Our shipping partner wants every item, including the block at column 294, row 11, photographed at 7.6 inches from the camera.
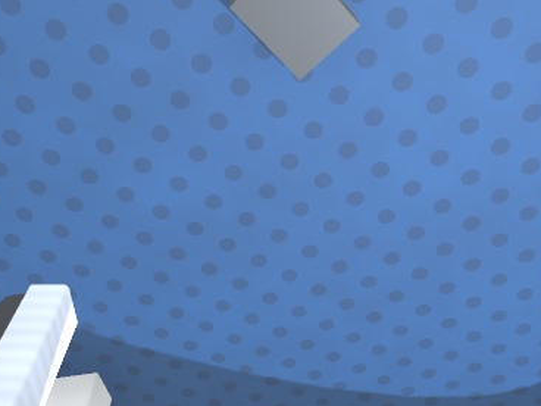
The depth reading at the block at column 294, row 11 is 10.5 inches.
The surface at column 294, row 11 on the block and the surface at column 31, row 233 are 8.6 inches apart.
